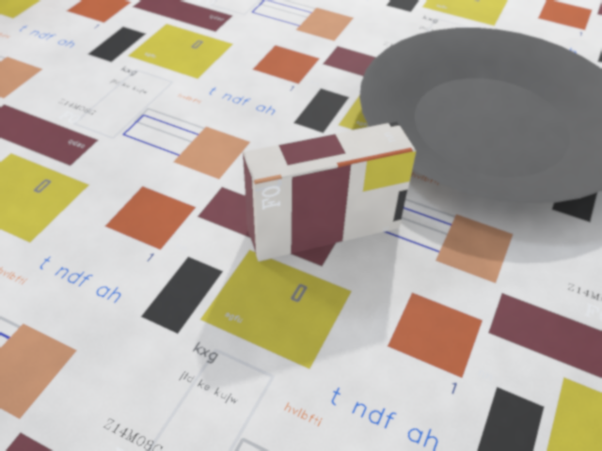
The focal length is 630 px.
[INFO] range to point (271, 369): 31.4 centimeters
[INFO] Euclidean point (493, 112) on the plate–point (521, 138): 3.1 centimeters
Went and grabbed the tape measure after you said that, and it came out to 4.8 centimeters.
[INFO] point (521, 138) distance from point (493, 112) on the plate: 4.8 centimeters
